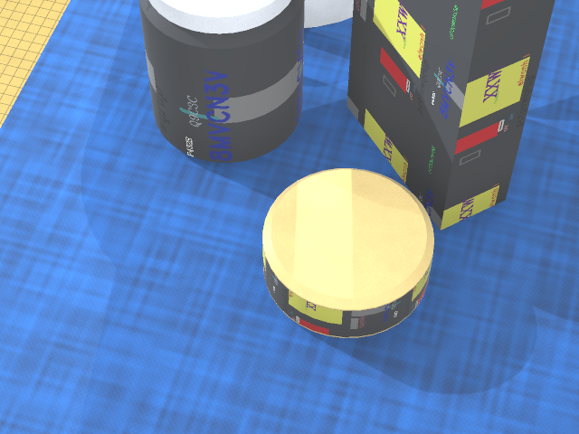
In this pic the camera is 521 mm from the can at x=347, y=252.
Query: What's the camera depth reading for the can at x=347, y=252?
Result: 521 mm
